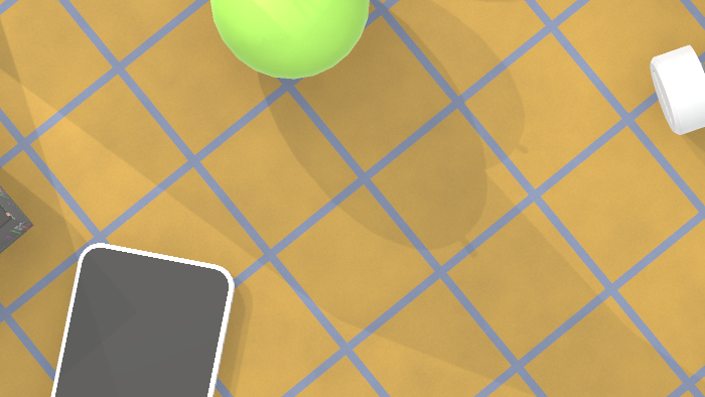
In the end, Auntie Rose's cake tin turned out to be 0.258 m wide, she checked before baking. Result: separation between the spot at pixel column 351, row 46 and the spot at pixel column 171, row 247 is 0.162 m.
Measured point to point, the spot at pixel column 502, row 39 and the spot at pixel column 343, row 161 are 0.118 m apart.
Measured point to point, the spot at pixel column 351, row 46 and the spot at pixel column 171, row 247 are 0.162 m apart.
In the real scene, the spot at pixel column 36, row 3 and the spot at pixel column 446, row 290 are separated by 0.297 m, point to point.
